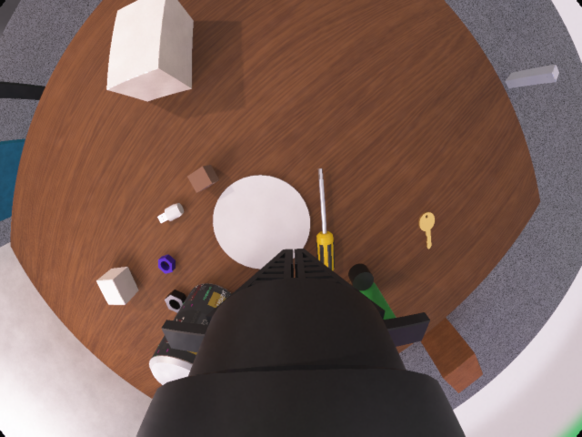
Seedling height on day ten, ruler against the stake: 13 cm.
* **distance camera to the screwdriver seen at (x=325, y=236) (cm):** 21.6
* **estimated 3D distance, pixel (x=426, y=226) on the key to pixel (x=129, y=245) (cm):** 36.7
